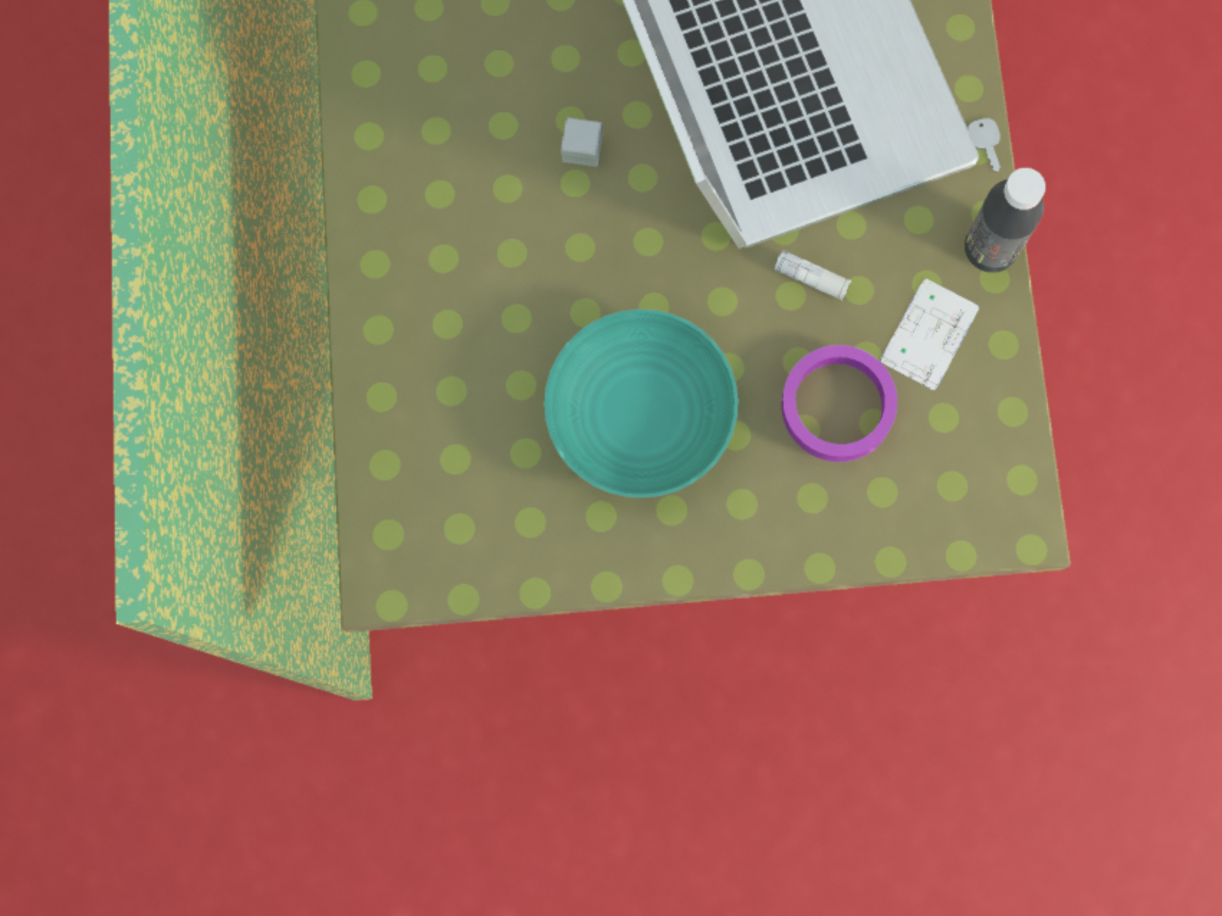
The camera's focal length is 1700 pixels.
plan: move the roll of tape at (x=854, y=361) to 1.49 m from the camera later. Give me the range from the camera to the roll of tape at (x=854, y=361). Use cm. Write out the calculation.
Physical size ≈ 9.6 cm
Endpoints: (788, 378), (889, 428)
Apparent size = √((889 - 788)² + (428 - 378)²) = 113 px
Distance from the camera = focal length · physical size / apparent size = 1700 · 9.6 / 113 = 144.4 cm
